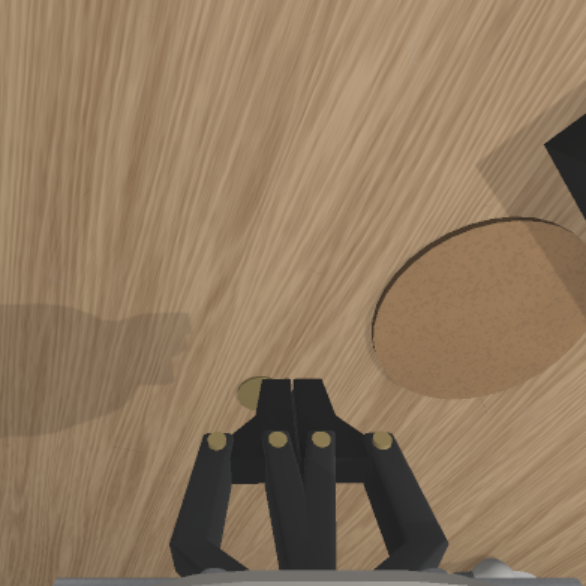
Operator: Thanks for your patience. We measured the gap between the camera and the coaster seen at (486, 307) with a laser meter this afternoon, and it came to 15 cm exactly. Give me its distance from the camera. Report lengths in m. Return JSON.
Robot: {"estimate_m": 0.15}
